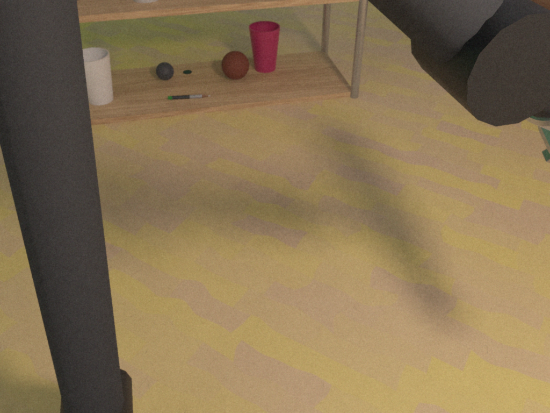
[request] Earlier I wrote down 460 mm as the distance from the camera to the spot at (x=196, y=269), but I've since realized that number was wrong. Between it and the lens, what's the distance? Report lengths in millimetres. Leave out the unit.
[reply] 804
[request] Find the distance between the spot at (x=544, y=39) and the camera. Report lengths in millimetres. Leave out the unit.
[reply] 273
